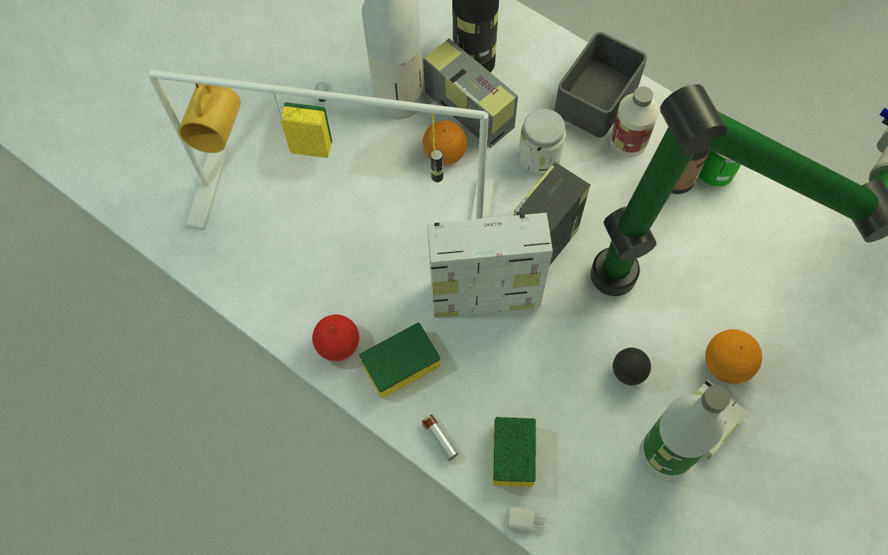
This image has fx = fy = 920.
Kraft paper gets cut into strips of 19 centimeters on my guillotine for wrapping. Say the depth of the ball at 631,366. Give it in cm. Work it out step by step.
Real span: about 5.5 cm
Endpoints: (612, 366), (650, 366)
Apparent span = 650 - 612 = 38 px
Depth = focal length * real span / apparent span = 920 * 5.5 / 38 = 133.2 cm
